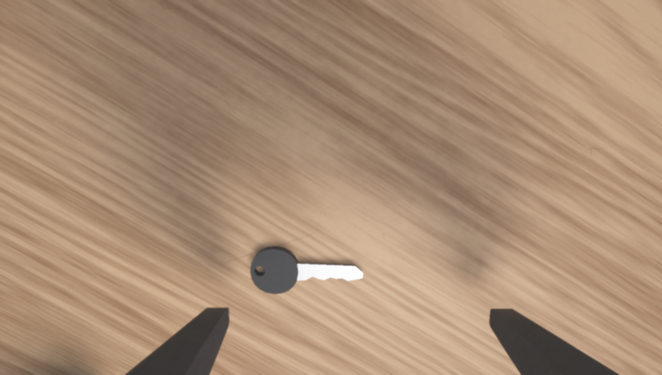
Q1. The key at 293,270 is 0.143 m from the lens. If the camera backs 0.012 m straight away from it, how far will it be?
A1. 0.155 m

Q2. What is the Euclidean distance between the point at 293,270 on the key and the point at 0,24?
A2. 0.131 m

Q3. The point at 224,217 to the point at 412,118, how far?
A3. 0.078 m

